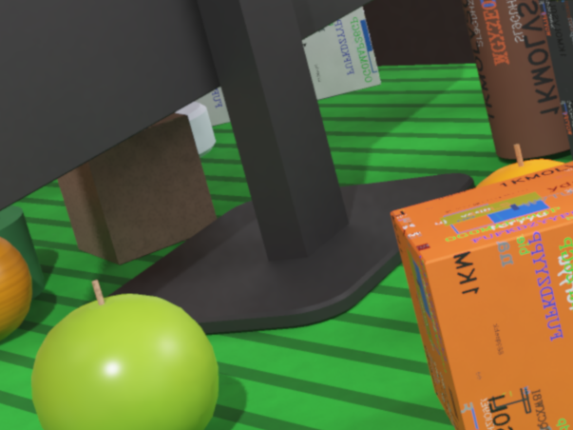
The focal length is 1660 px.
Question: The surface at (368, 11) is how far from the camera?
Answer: 107.9 inches.

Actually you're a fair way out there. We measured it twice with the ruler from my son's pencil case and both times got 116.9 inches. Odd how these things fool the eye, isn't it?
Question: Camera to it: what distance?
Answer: 116.9 inches.

